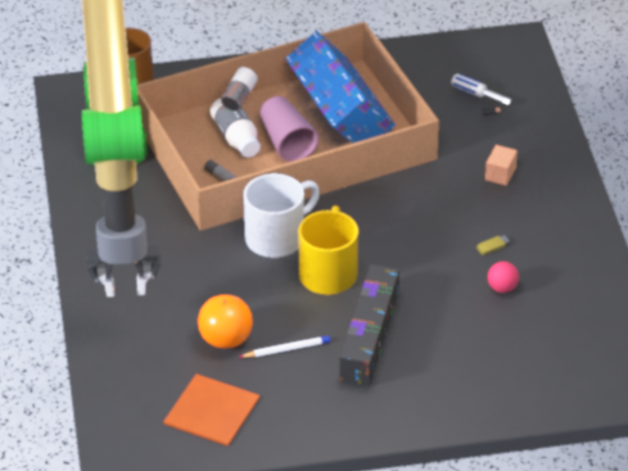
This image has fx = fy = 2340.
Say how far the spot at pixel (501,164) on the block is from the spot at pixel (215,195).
0.43 meters
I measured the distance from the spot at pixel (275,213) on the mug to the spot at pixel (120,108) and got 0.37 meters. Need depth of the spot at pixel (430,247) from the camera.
3.4 meters
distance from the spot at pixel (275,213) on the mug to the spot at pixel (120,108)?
0.37 meters
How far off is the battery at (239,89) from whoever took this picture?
3.53 meters
